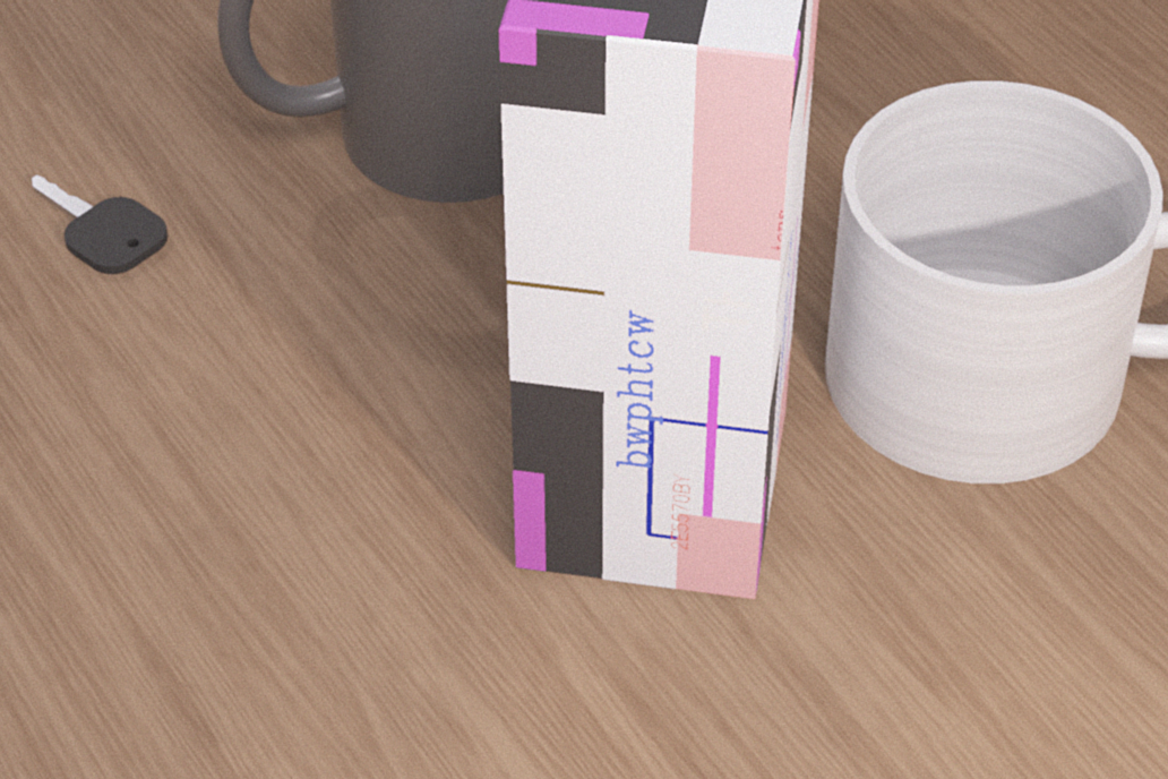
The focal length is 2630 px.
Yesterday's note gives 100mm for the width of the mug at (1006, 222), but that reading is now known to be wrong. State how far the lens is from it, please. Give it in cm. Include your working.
Actual span ≈ 10.4 cm
Edges: (845, 163), (1122, 388)
Span in pixels = √((1122 - 845)² + (388 - 163)²) = 357 px
Depth = focal length · actual span / span in pixels = 2630 · 10.4 / 357 = 76.6 cm
